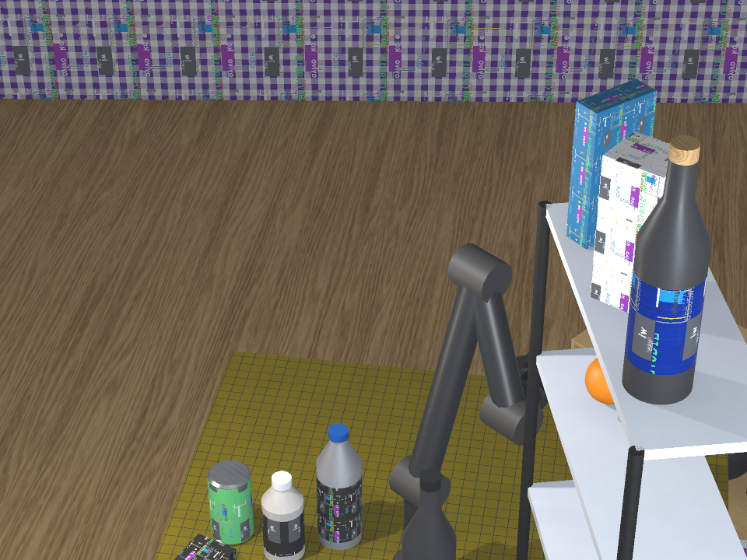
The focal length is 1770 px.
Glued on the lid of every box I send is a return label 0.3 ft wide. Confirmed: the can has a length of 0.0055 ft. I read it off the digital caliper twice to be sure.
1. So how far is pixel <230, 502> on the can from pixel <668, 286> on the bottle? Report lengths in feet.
3.5 ft.
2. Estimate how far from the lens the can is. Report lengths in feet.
8.8 ft.
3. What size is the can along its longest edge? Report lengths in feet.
I think there's been a mix-up: it looks like 0.4 ft, not 0.0055 ft.
